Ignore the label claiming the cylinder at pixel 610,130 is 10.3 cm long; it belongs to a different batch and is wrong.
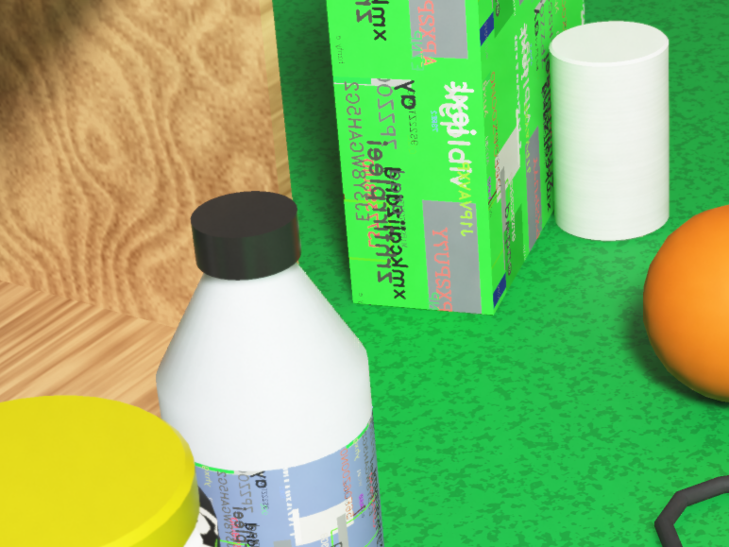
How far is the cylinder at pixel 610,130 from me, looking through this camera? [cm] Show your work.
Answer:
True size ≈ 9.2 cm
Edges: (608, 22), (610, 241)
Size in pixels = sqrt((610 - 608)^2 + (241 - 22)^2) = 219 px
Focal length ≈ 2130 px
Distance = focal length * true size / size in pixels = 2130 * 9.2 / 219 = 89.5 cm
